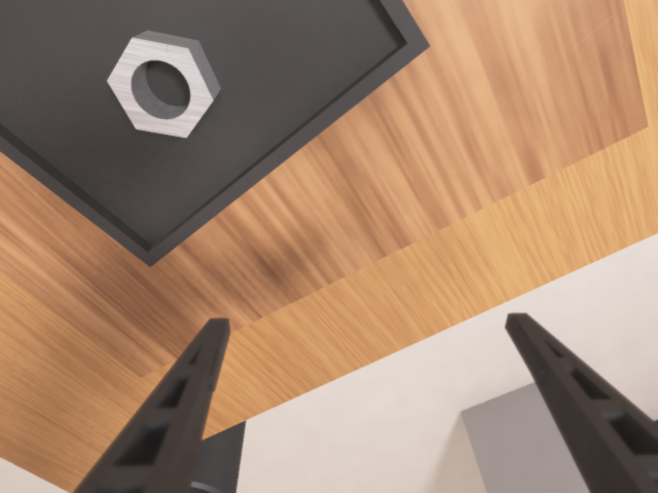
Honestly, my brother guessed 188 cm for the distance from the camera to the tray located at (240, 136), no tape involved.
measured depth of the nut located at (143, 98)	20 cm
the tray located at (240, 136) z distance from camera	22 cm
